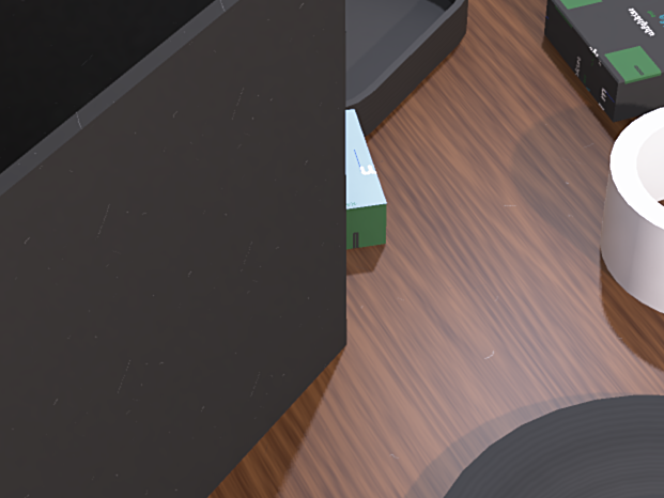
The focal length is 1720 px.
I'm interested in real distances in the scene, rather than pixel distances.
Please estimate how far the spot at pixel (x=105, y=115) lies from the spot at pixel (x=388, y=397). I'd say 249 millimetres.
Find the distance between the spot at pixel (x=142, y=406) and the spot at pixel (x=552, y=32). They're about 385 millimetres apart.
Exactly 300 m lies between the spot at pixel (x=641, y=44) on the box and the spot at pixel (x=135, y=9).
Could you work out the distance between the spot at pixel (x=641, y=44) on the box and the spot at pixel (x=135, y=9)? About 295 millimetres, going by the photo. Is 300 m a typo?
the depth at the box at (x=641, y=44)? Estimated at 870 millimetres.
